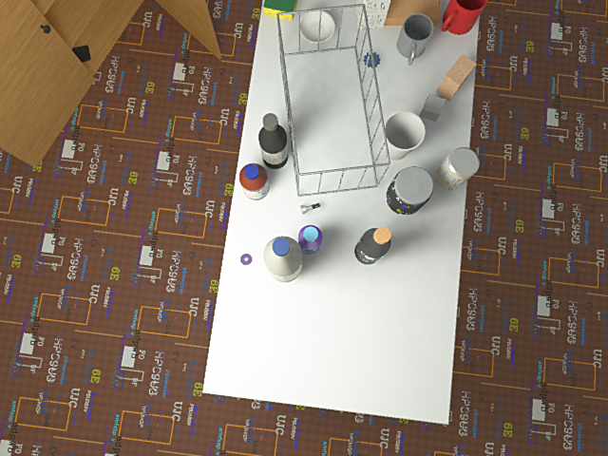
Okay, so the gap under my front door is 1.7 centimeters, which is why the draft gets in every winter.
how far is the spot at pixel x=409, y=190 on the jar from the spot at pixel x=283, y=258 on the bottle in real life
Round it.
34 centimeters
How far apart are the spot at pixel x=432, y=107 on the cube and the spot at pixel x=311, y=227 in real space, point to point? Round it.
42 centimeters
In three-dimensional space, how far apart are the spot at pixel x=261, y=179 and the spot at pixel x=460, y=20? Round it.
61 centimeters
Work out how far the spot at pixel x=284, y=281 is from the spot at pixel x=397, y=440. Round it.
110 centimeters
